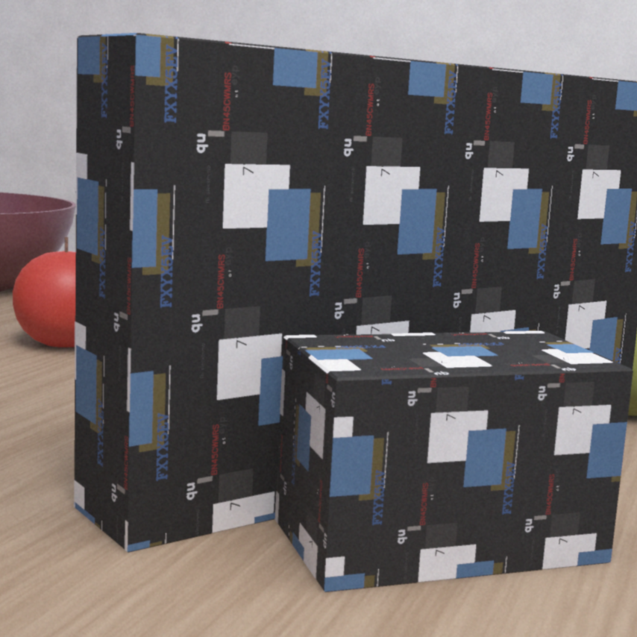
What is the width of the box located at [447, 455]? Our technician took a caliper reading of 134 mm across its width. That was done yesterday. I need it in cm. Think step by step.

Actual span: about 13.4 cm (given)
Answer: 13.4 cm
